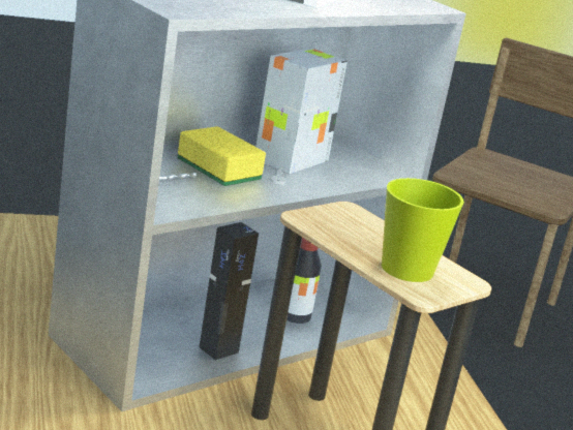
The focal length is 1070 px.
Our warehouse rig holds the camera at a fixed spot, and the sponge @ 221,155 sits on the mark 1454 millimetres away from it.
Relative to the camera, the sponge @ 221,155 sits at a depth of 1454 millimetres.
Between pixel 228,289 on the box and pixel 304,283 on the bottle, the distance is 189 millimetres.
